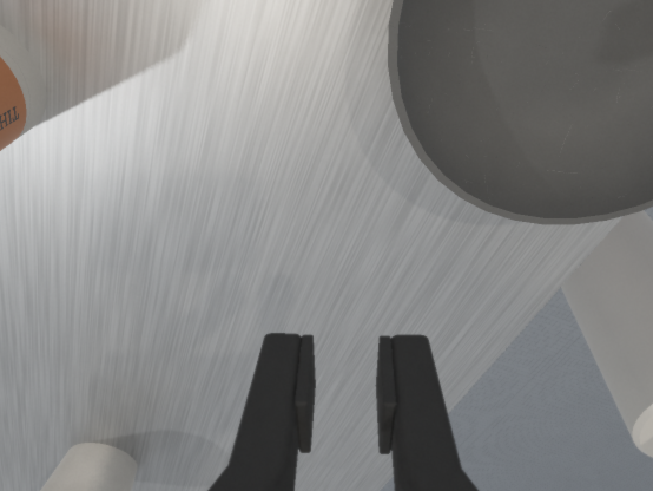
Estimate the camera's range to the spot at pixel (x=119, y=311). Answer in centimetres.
28.4 centimeters.
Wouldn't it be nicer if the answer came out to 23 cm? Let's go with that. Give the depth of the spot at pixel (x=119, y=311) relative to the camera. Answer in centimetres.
28.4 centimeters.
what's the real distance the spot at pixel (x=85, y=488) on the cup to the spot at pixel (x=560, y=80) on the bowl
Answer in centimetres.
38.7 centimeters.
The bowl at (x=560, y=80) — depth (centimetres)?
18.1 centimeters.
